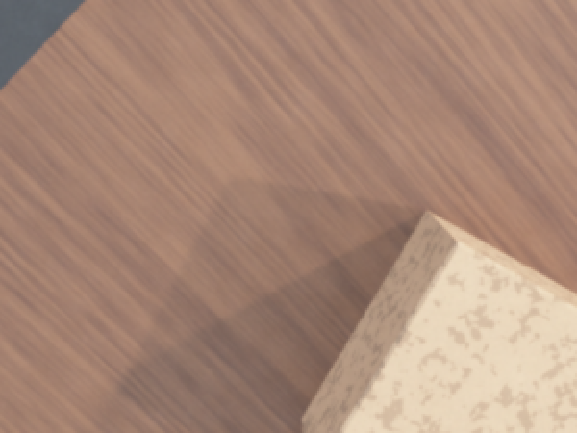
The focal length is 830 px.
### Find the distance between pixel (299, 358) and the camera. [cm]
23.6 cm

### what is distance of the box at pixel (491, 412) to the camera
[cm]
19.2 cm

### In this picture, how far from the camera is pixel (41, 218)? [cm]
22.9 cm

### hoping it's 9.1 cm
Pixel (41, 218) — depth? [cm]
22.9 cm

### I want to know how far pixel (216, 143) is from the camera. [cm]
22.6 cm

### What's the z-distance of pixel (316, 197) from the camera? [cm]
22.8 cm

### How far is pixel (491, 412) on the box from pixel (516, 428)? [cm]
0.7 cm

